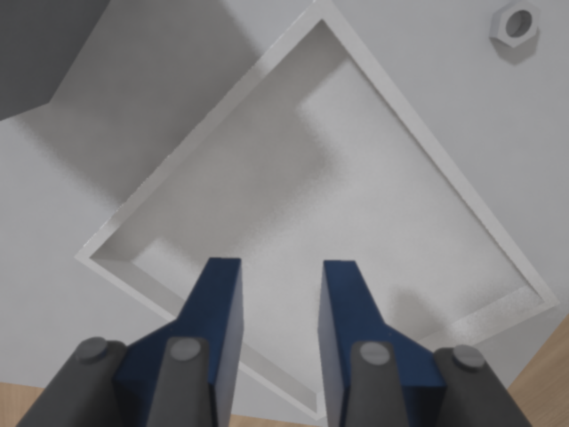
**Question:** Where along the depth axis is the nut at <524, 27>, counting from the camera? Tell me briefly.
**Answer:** Maybe 0.093 m.

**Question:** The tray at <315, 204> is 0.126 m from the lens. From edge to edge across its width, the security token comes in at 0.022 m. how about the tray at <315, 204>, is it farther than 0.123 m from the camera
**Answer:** yep

